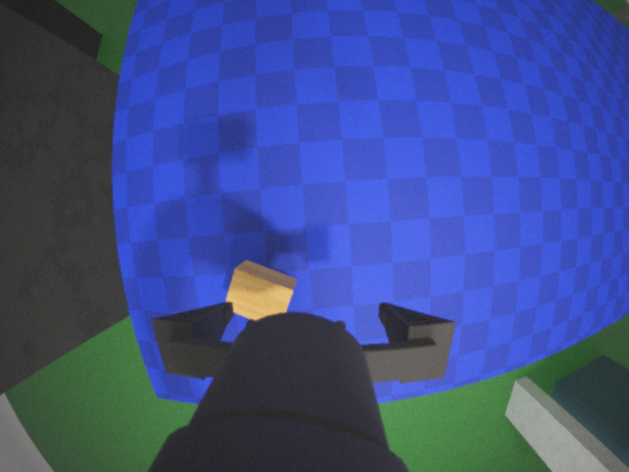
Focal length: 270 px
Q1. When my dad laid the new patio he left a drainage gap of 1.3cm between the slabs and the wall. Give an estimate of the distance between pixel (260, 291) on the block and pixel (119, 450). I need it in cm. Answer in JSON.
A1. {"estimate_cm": 262.4}

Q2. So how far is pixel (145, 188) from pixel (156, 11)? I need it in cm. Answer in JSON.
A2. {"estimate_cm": 25.9}

